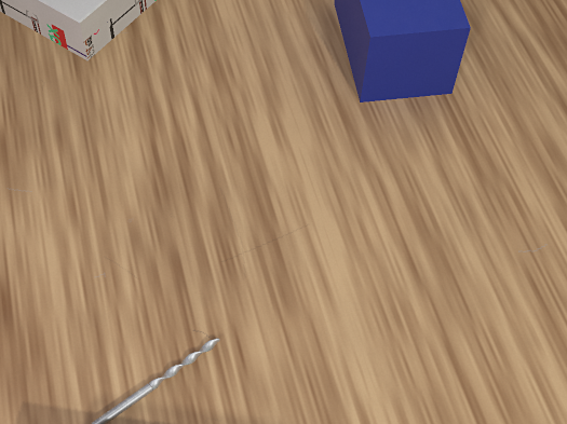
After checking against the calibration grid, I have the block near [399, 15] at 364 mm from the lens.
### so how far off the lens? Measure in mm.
Depth: 364 mm.

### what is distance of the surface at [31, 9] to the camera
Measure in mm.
That's 394 mm.

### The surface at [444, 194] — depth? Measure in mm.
361 mm from the camera.

